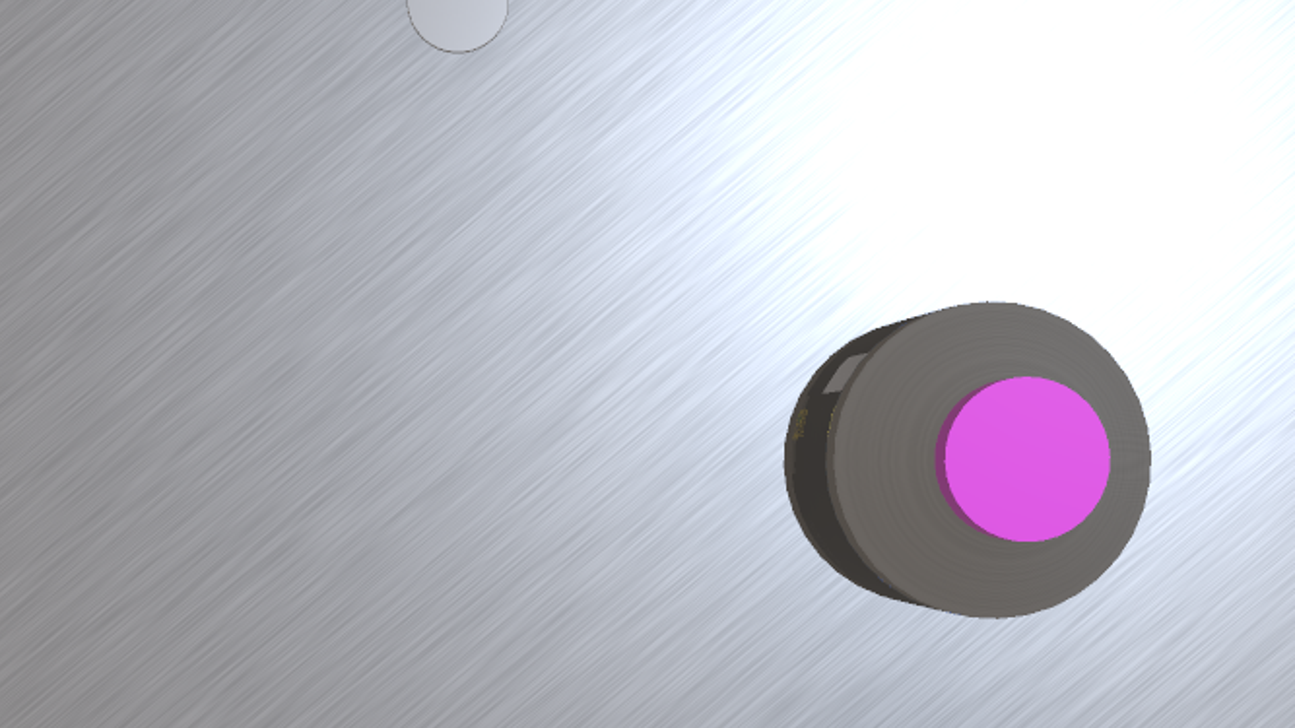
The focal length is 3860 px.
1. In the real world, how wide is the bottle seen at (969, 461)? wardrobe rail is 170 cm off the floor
6 cm
